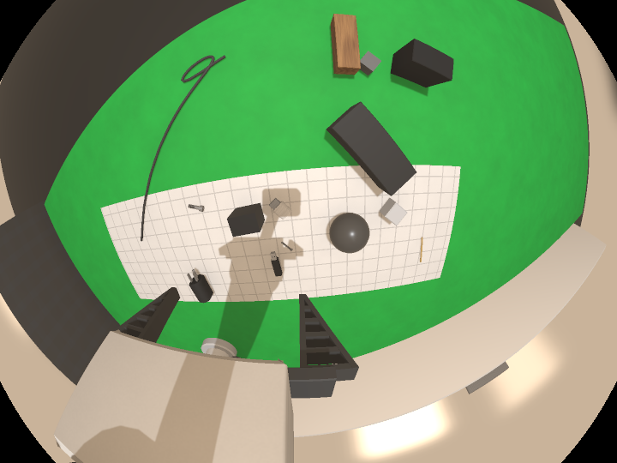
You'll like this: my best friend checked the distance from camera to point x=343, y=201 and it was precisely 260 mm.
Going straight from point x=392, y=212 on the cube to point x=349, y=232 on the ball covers 65 mm.
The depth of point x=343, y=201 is 260 mm.
